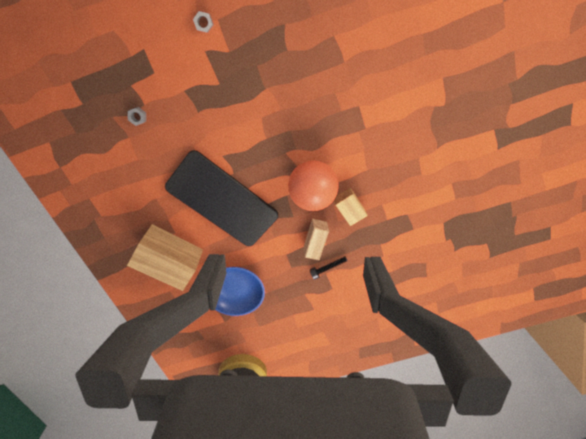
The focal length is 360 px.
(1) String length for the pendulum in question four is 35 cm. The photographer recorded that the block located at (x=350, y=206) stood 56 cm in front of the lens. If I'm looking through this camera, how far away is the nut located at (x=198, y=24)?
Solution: 46 cm
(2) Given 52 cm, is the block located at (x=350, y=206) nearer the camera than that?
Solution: No
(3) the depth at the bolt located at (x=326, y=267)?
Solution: 63 cm
